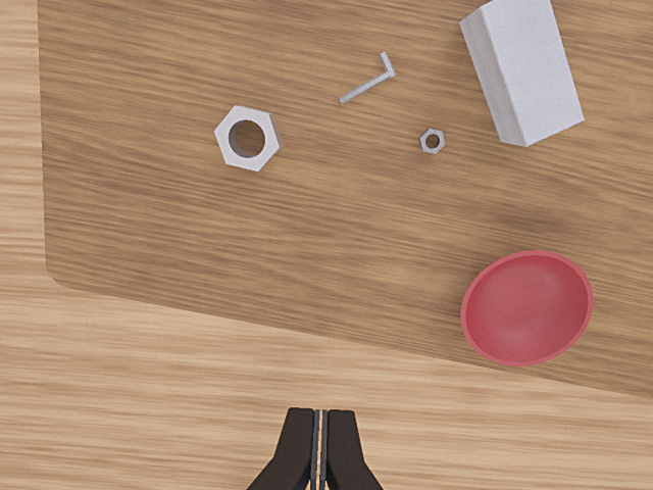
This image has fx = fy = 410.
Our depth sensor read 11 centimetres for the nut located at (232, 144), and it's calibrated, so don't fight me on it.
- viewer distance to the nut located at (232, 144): 11 centimetres
